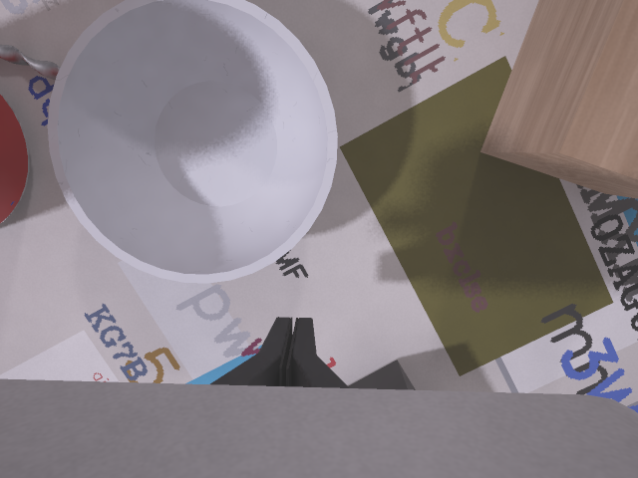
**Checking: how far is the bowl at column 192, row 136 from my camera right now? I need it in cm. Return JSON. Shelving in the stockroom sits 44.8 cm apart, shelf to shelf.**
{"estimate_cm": 16.7}

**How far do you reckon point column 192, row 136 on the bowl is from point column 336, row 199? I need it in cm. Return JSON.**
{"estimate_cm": 5.9}

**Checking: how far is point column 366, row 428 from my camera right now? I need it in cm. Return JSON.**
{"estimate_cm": 5.2}

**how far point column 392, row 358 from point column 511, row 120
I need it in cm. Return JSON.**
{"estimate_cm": 10.3}

